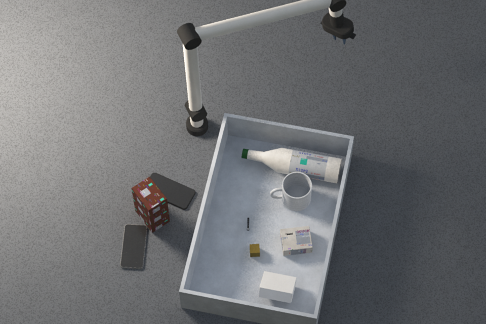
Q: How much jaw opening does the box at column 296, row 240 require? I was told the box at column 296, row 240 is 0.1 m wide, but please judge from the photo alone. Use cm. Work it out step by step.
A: Depth ≈ 428.7 cm
Endpoints: (281, 242), (311, 239)
Size in the image = √((311 − 281)² + (242 − 239)²) = 30 px
Focal length ≈ 1450 px
True size = depth × size in the image / focal length = 428.7 × 30 / 1450 = 8.9 cm
